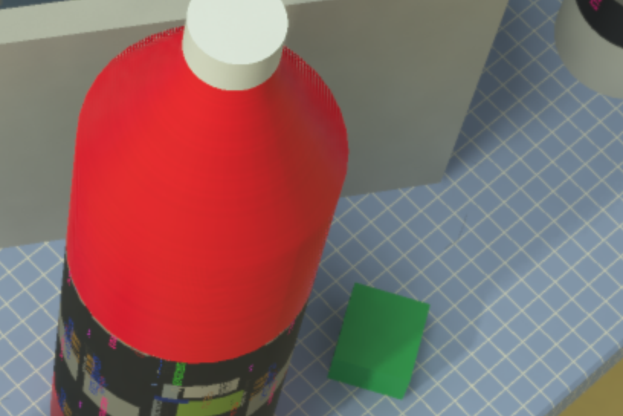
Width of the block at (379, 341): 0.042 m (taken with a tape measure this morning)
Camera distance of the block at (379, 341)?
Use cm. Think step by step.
Real span = 4.2 cm (given)
Edge pixels: (341, 330), (417, 352)
Span in the image = √((417 - 341)² + (352 - 330)²) = 79 px
Focal length ≈ 2630 px
Distance from the camera = focal length × real span / span in the image = 2630 × 4.2 / 79 = 139.8 cm
